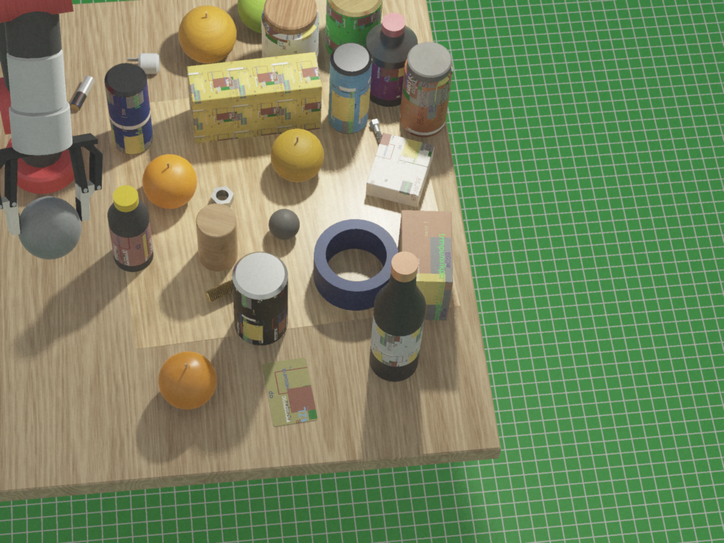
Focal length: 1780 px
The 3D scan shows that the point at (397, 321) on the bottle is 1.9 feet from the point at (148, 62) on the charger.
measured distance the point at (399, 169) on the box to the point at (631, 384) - 2.9 feet
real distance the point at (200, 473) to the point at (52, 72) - 1.8 feet
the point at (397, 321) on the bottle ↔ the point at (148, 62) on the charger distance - 1.9 feet
